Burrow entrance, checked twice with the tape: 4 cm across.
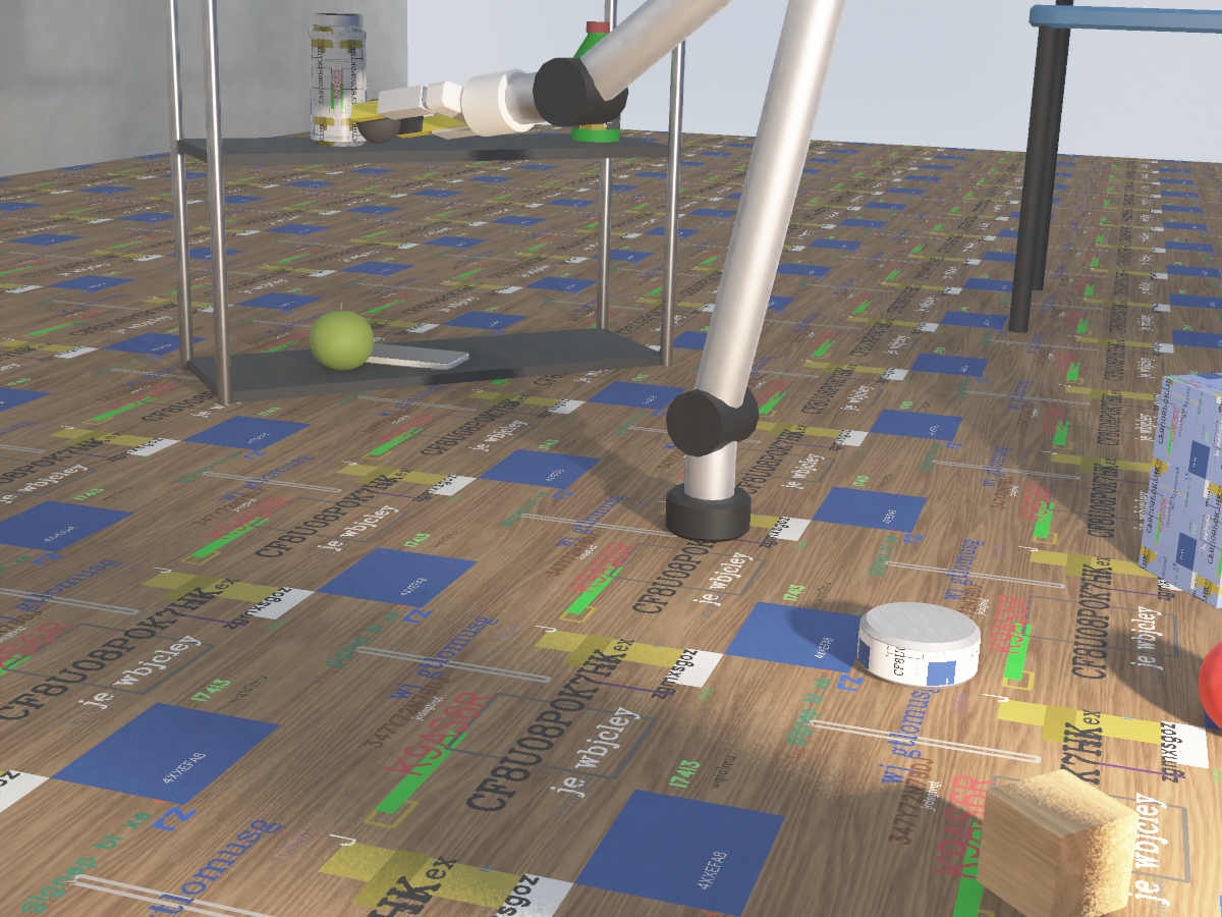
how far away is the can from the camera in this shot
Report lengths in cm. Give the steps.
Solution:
Actual span ≈ 8.2 cm
Opposite edges: (859, 639), (977, 651)
Span in the image = √((977 − 859)² + (651 − 639)²) = 119 px
Focal length ≈ 1590 px
Depth = focal length × actual span / span in the image = 1590 × 8.2 / 119 = 109.6 cm
